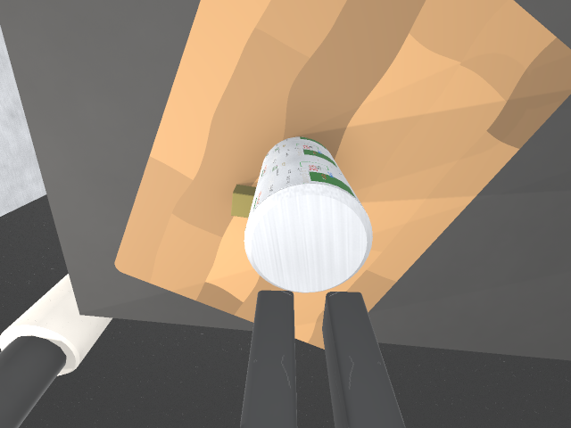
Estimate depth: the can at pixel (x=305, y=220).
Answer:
roughly 13 centimeters
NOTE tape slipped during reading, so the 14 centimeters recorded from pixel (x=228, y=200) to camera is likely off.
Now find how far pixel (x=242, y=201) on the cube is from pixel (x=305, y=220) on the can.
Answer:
roughly 11.5 centimeters
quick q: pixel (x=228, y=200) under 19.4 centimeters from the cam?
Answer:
no
